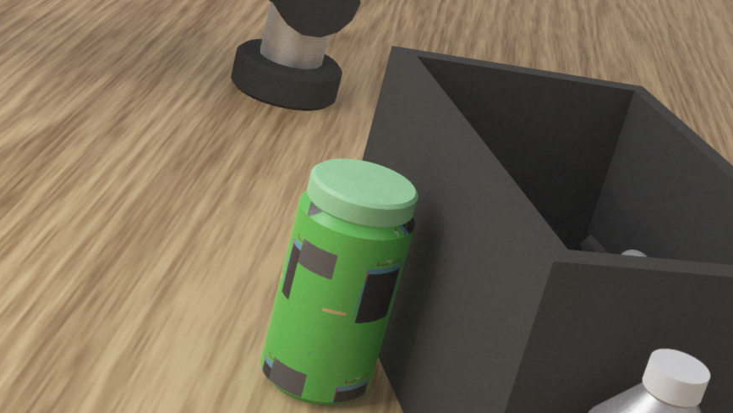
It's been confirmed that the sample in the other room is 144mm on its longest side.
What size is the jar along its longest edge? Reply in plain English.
The longest visible dimension of the jar is 144mm.
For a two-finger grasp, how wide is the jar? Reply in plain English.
For the jar, the width is 66mm.
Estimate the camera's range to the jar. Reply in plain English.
The jar has a depth from the camera of 711mm.
